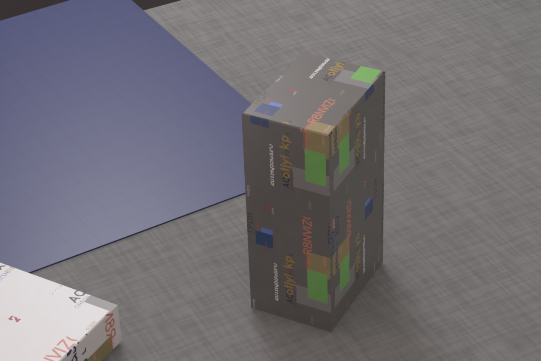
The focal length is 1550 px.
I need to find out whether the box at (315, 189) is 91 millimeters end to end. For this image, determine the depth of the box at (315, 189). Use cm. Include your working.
Physical span ≈ 18.6 cm
Opposite edges: (310, 325), (314, 55)
Span in the image = √((314 − 310)² + (325 − 55)²) = 270 px
Depth = focal length × physical span / span in the image = 1550 × 18.6 / 270 = 106.8 cm
